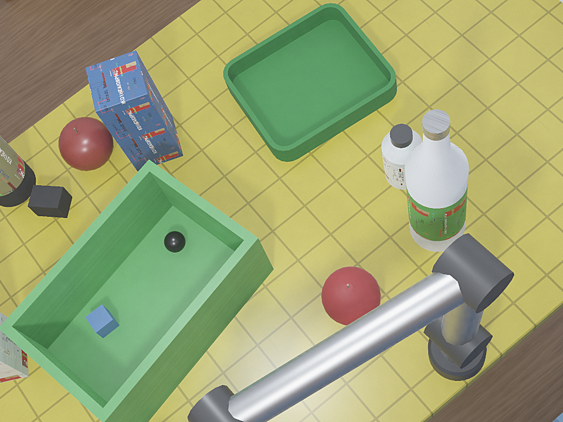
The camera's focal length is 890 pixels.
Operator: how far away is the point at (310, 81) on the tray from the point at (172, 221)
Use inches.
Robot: 11.9 in
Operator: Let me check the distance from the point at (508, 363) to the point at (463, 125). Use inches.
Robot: 36.6 in
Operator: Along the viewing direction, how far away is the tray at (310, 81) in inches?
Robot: 53.8 in
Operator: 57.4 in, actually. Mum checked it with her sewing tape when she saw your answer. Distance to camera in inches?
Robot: 57.4 in
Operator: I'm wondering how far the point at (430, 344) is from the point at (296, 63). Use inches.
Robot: 21 in
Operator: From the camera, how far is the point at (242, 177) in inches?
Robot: 55.6 in
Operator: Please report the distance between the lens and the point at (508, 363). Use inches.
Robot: 86.2 in
